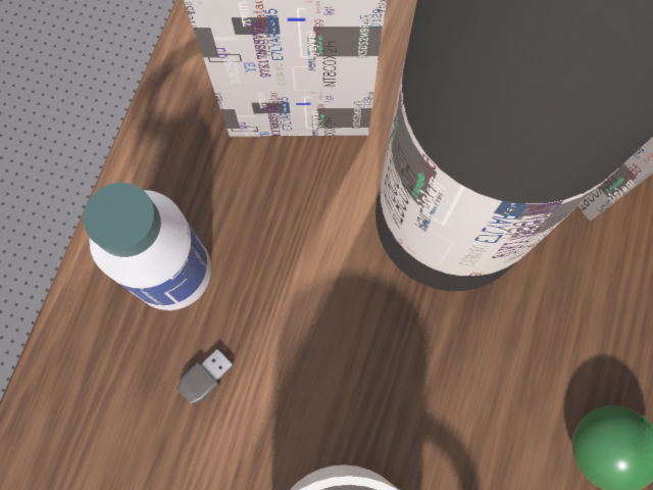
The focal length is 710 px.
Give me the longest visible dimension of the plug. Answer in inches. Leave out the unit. 1.2
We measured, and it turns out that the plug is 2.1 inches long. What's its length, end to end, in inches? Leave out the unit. 2.1
